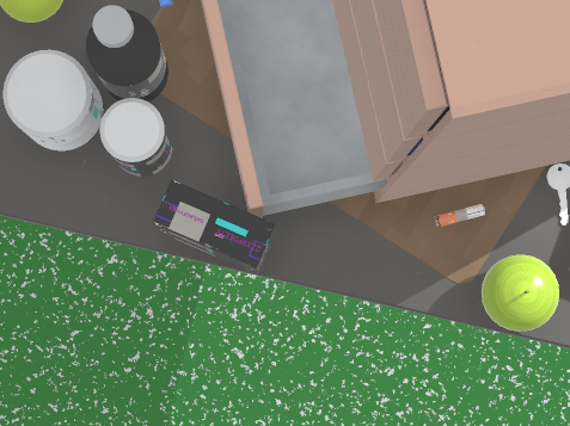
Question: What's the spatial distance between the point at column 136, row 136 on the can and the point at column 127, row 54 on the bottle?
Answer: 3 inches.

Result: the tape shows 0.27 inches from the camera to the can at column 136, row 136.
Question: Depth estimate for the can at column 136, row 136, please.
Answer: 0.27 inches can't be right. It looks like about 54 inches.

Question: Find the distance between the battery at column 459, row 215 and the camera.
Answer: 58 inches.

